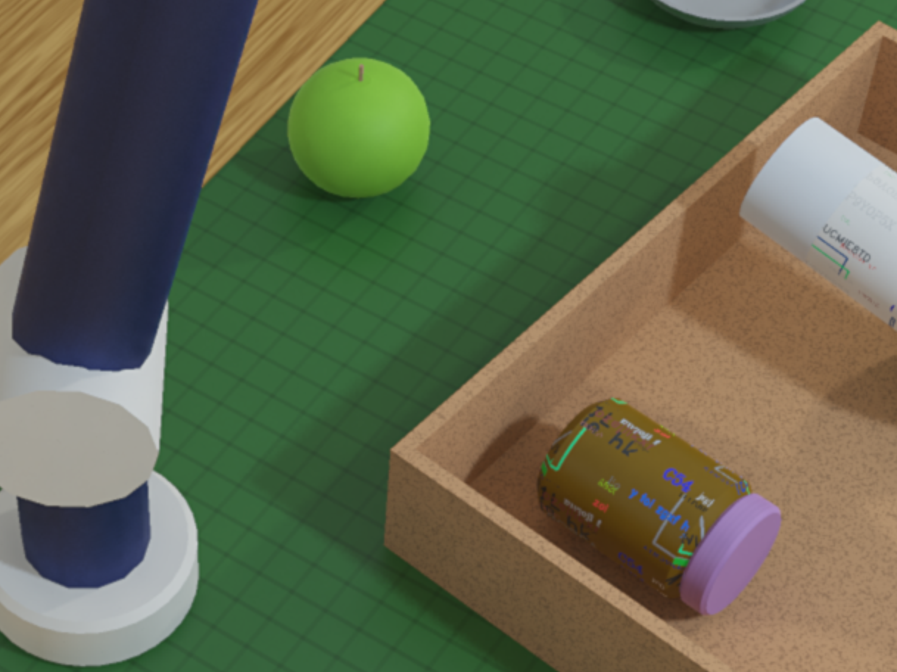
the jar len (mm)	109
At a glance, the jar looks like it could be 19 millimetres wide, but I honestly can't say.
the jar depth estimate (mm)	1100
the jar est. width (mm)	63
